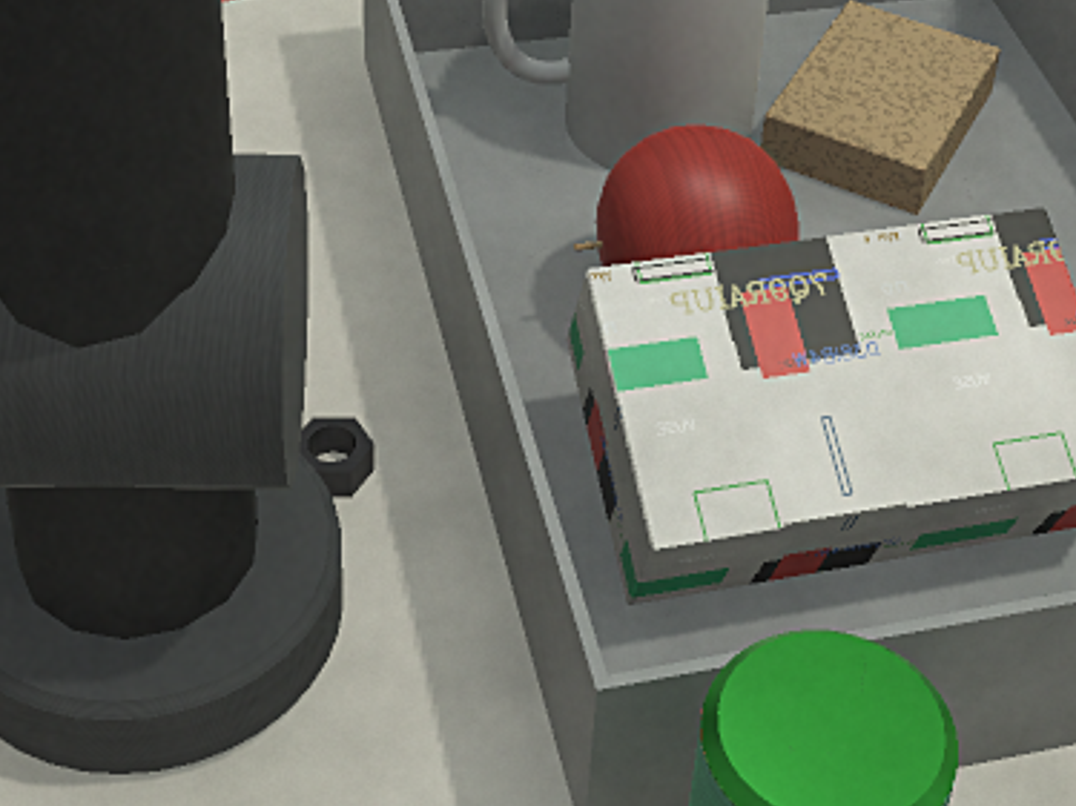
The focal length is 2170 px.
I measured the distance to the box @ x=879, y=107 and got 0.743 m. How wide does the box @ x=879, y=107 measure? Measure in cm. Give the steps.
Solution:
Depth ≈ 74.3 cm (from the question)
Edge pixels: (794, 74), (965, 134)
Size in pixels = √((965 − 794)² + (134 − 74)²) = 181 px
Real size = depth × size in pixels ÷ focal length = 74.3 × 181 ÷ 2170 = 6.2 cm
